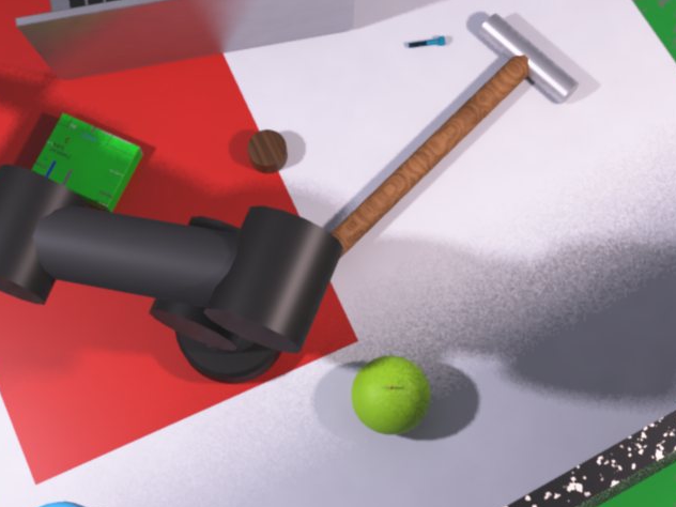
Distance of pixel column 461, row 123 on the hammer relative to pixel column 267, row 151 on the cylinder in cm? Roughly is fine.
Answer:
Looks like 19 centimetres.
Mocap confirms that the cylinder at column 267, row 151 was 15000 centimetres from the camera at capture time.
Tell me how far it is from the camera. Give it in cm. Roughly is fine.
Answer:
About 129 centimetres, going by the photo. Is 15000 centimetres a typo?
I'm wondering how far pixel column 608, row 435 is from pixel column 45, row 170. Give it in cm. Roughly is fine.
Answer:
I get 60 centimetres.
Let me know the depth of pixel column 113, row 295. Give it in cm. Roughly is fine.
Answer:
Pixel column 113, row 295 sits about 127 centimetres away.
